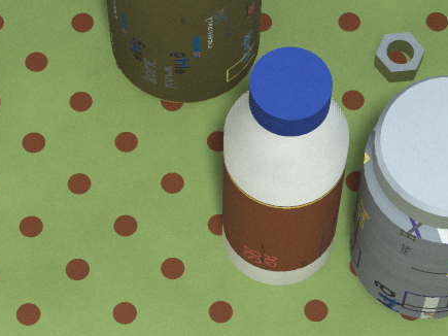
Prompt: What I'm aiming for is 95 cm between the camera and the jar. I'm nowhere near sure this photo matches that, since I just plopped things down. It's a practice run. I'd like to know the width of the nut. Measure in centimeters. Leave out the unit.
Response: 2

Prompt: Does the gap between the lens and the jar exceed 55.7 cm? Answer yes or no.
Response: Yes

